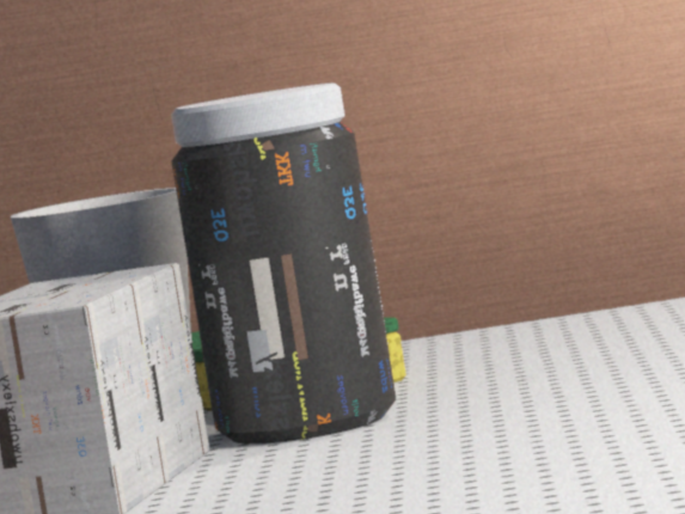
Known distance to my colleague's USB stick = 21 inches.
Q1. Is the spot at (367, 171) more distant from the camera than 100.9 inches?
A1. no

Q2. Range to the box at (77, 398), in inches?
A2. 39.6 inches

